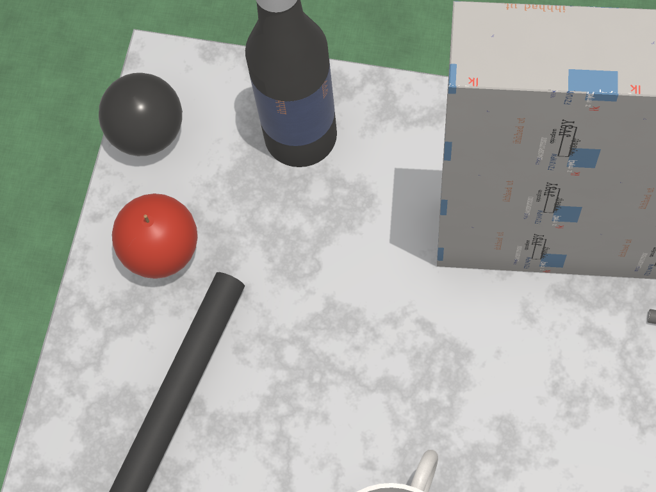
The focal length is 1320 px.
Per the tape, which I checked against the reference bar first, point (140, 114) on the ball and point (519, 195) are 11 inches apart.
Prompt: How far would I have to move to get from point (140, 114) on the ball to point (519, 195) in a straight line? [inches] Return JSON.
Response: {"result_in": 11}

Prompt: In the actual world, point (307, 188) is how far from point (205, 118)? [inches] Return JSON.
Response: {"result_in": 3.7}

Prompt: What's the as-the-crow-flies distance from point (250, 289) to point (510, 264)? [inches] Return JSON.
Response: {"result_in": 7.1}

